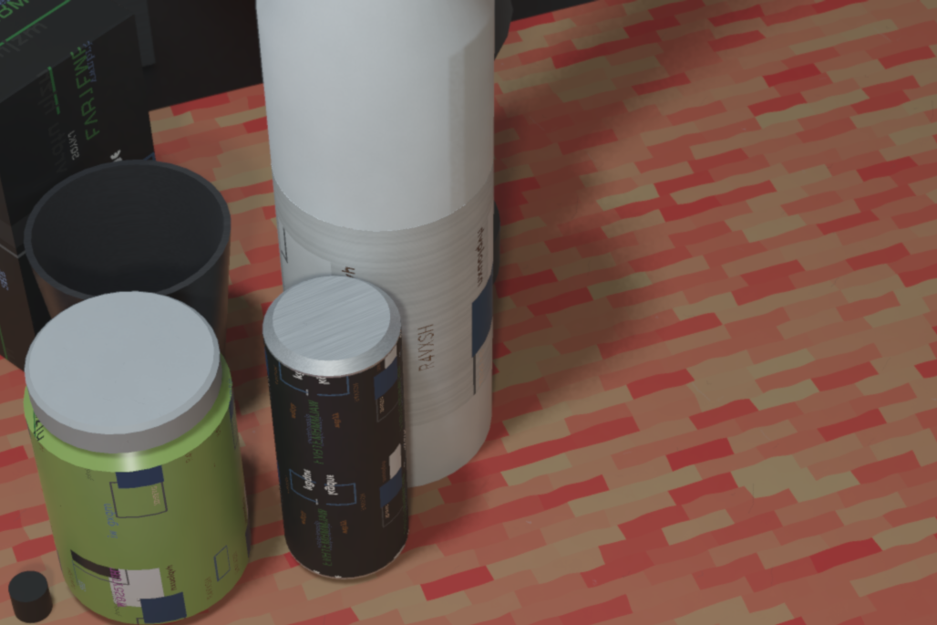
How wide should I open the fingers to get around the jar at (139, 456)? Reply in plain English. I'd estimate 0.078 metres.
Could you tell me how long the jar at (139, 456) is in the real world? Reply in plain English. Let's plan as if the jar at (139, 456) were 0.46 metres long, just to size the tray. Looks like 0.138 metres.
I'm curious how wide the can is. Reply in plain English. 0.051 metres wide.
